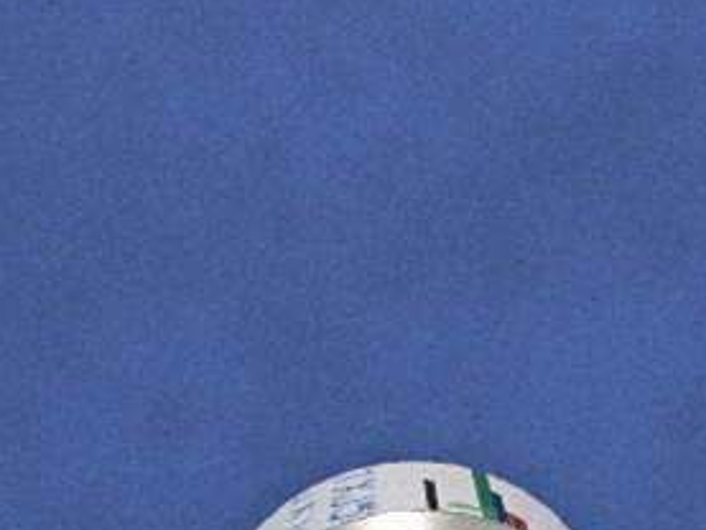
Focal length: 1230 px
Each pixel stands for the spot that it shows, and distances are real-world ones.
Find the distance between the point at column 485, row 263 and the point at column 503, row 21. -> about 2 inches
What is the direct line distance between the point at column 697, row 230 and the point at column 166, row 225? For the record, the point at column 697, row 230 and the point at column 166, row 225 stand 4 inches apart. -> 4 inches
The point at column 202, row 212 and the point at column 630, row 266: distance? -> about 3 inches
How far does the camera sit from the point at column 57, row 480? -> about 10 inches
